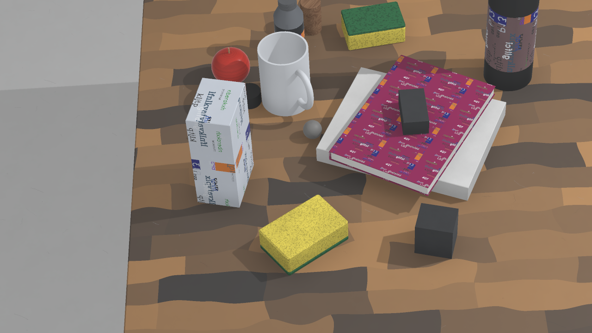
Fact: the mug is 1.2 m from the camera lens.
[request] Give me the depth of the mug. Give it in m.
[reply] 1.2
